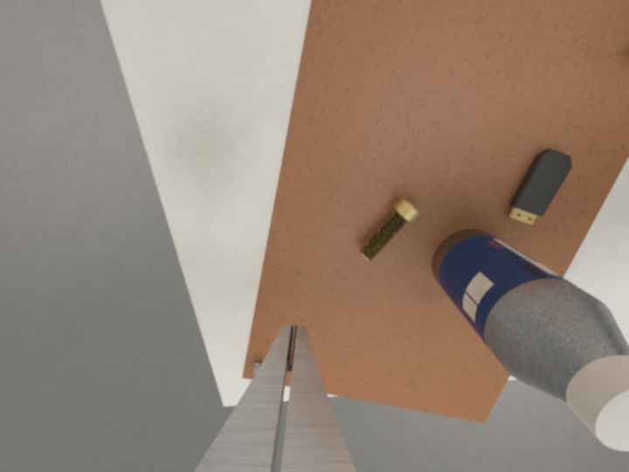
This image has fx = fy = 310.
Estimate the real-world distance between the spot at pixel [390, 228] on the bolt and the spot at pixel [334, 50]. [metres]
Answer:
About 0.115 m.
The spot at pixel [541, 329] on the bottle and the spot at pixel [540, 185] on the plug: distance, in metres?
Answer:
Approximately 0.113 m.
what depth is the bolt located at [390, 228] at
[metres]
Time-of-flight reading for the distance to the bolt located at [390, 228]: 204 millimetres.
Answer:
It's 0.204 m, as stated.
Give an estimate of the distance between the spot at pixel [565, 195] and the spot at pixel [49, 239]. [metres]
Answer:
Straight line: 1.341 m.
